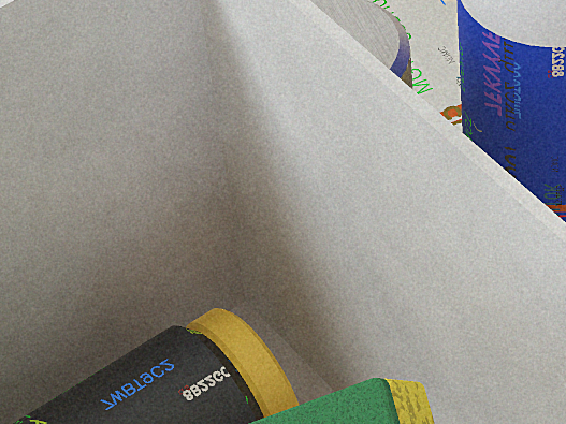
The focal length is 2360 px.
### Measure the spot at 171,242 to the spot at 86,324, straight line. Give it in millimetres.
It comes to 47 millimetres.

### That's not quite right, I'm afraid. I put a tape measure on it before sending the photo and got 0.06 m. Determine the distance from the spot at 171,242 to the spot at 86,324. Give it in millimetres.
I'll go with the given 60 millimetres.

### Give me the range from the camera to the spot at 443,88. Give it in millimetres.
It's 1379 millimetres away.

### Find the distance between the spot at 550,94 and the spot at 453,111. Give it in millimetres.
It comes to 223 millimetres.

